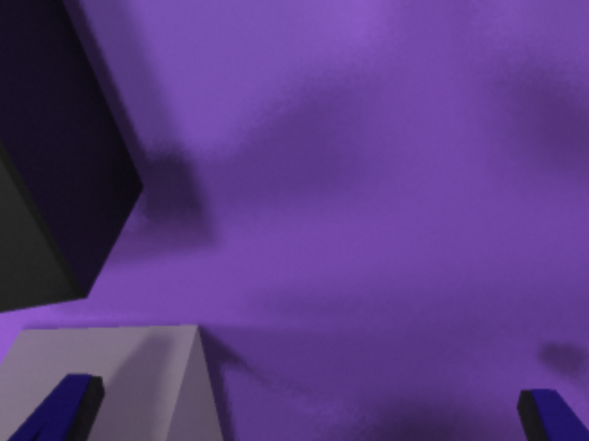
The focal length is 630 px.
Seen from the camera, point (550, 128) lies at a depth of 10.6 cm.
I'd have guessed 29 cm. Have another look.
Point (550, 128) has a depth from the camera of 10.6 cm.
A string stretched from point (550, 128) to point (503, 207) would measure 1.7 cm.
